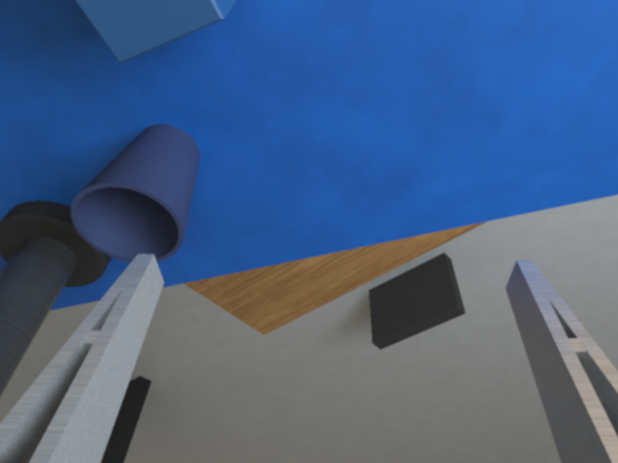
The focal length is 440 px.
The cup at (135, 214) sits 31.8cm from the camera.
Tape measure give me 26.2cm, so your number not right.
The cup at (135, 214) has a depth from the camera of 26.2cm.
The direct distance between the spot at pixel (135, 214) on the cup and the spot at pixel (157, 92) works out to 7.1cm.
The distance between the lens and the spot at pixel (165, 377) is 184.8cm.
